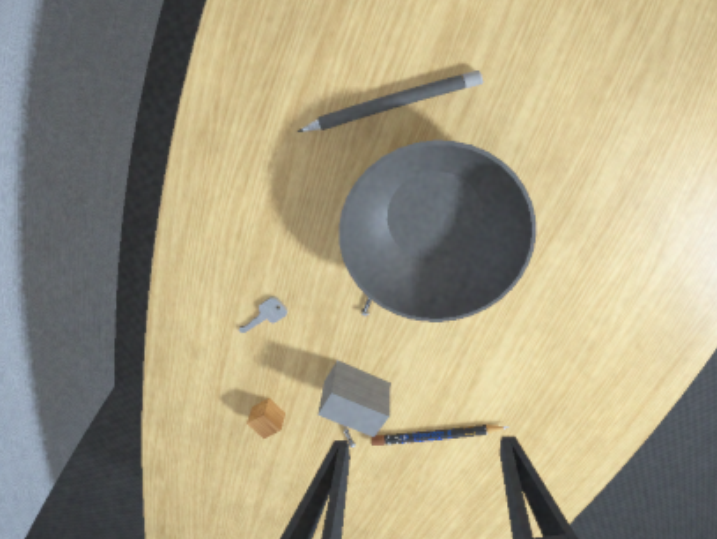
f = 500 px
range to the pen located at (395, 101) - 314mm
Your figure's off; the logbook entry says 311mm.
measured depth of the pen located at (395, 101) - 311mm
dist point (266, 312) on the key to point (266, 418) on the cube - 102mm
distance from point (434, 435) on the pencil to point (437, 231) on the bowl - 203mm
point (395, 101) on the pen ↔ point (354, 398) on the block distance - 228mm
